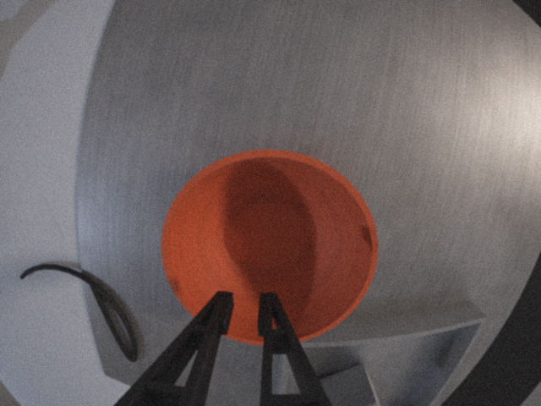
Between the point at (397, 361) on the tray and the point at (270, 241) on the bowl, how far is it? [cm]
about 16.5cm
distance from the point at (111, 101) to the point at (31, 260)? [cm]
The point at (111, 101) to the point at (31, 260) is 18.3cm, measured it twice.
18.3cm
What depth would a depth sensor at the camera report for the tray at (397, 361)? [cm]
about 17.4cm
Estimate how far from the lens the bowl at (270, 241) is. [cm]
about 14.6cm
